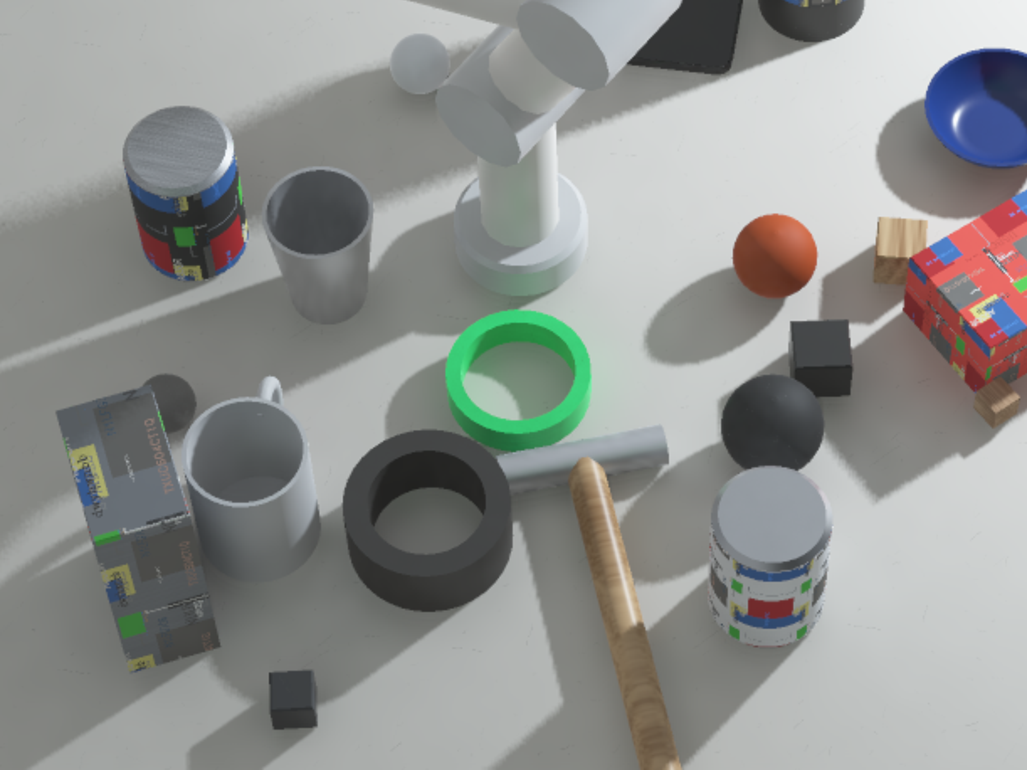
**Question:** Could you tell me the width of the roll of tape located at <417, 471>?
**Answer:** 11 cm.

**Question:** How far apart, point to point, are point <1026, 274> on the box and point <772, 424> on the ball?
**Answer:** 20 cm.

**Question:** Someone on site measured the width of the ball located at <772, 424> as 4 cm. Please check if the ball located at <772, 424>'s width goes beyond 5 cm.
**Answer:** Nope.

